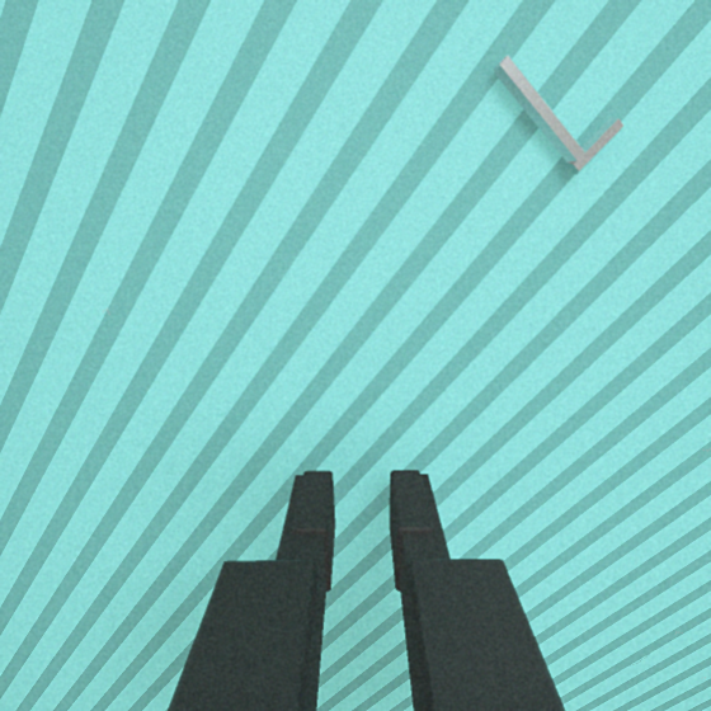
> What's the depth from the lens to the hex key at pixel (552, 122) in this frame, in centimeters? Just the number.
8.5
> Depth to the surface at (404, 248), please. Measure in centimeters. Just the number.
10
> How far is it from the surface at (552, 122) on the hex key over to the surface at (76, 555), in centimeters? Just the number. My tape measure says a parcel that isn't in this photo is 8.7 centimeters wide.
21.6
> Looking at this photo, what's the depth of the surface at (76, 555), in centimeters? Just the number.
14.4
